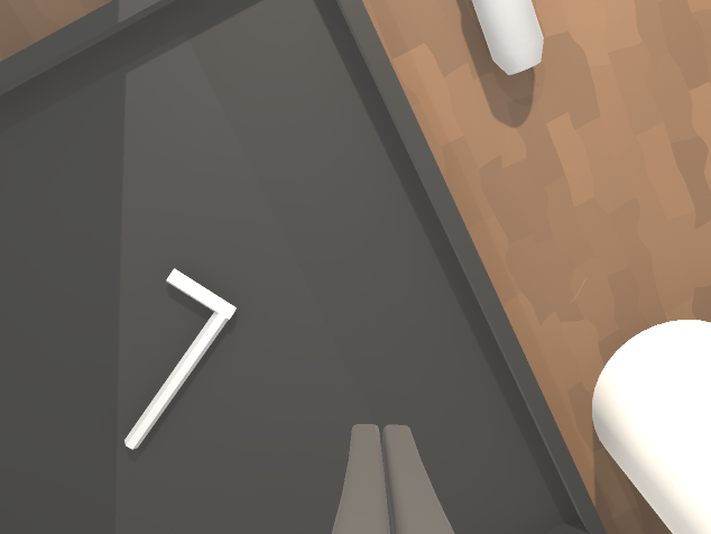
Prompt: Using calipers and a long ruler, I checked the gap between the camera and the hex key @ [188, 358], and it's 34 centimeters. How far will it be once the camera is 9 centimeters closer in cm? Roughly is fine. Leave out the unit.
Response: 25

